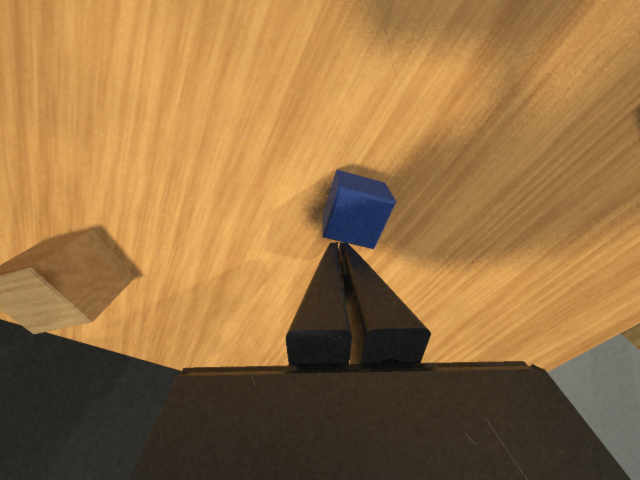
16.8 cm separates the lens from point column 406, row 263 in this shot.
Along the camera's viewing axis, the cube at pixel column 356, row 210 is 11.7 cm out.
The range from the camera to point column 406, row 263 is 16.8 cm.
